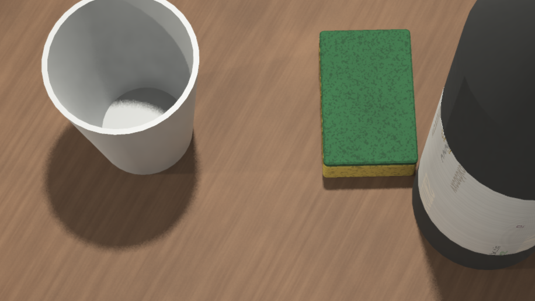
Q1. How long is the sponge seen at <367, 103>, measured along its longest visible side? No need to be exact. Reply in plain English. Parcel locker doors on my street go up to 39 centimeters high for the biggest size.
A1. Around 9 centimeters long.

